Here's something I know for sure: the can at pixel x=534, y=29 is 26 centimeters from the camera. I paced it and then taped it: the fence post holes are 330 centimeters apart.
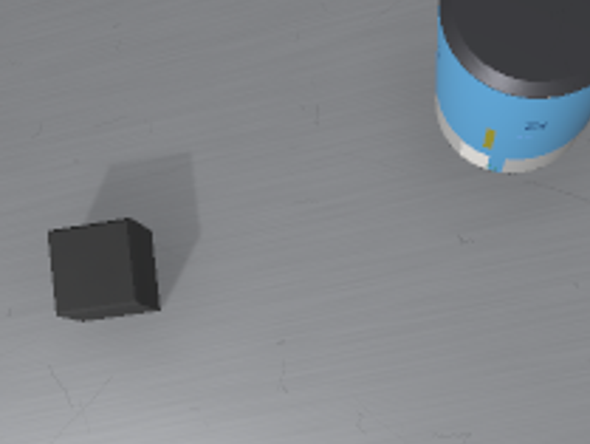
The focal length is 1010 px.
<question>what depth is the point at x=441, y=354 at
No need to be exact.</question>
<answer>approximately 34 centimeters</answer>
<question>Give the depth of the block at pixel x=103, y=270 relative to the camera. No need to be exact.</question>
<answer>approximately 33 centimeters</answer>
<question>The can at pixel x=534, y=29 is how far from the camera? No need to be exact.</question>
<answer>26 centimeters</answer>
